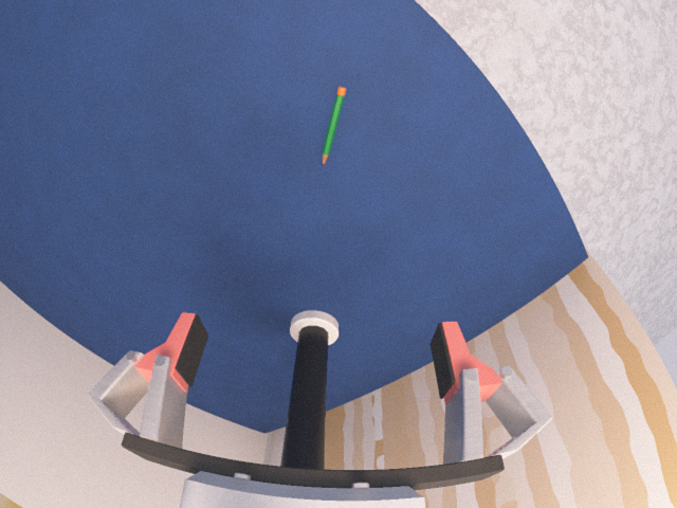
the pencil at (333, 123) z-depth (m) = 0.321
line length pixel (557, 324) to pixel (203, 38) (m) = 0.706
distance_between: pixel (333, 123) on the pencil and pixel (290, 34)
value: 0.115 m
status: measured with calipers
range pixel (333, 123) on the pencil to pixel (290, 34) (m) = 0.115
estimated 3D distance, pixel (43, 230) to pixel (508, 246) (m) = 0.897
